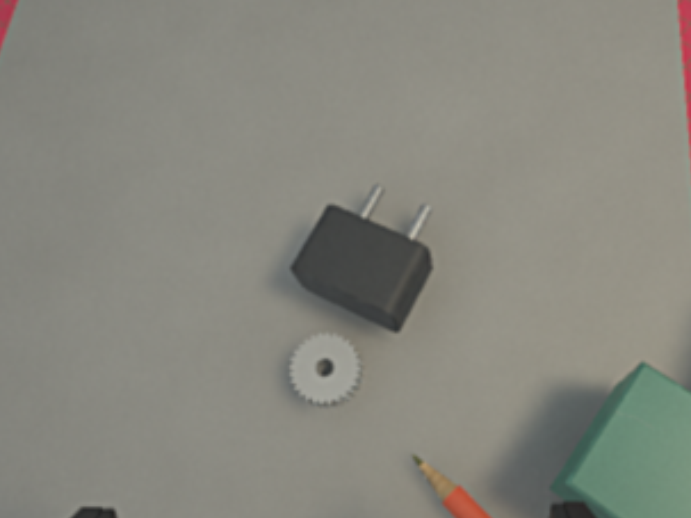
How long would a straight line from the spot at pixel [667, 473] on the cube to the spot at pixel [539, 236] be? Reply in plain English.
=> It comes to 95 mm.
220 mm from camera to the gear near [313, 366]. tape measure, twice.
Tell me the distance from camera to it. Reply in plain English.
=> Depth: 220 mm.
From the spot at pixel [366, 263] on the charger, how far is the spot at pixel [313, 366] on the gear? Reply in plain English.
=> It comes to 38 mm.
